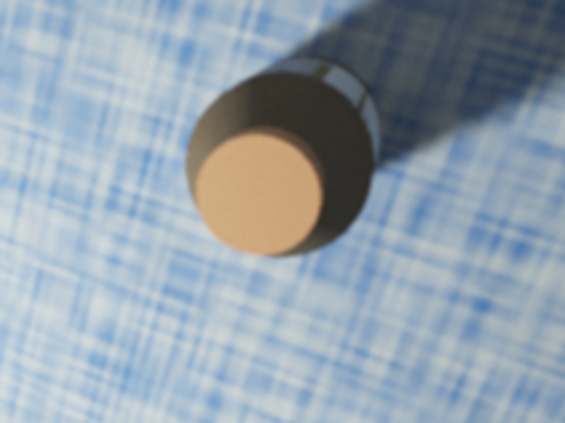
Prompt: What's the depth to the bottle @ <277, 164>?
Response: 0.204 m

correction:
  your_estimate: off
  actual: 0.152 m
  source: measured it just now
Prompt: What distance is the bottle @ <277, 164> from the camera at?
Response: 0.152 m

